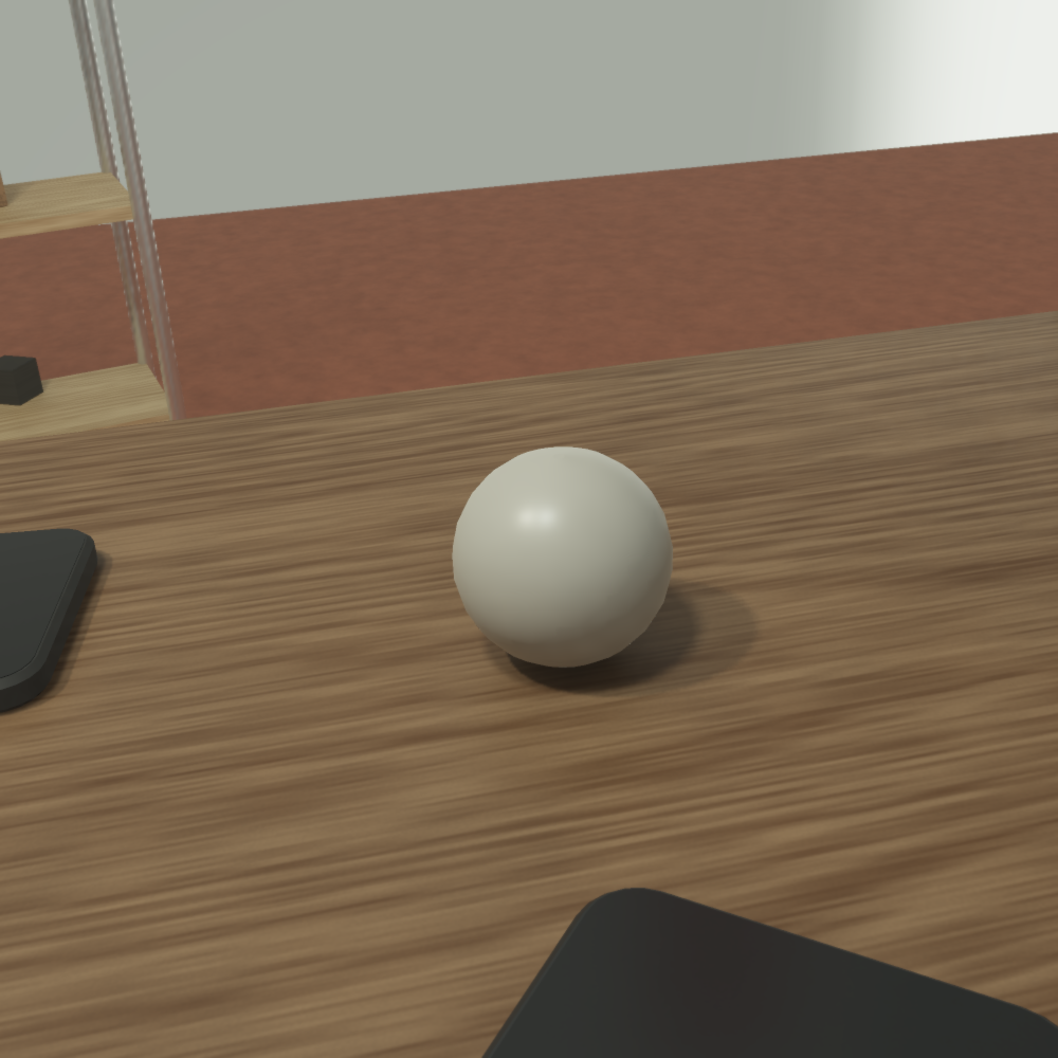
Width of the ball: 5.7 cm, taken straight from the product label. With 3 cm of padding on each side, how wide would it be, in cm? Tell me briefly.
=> That comes to 11.7 cm.
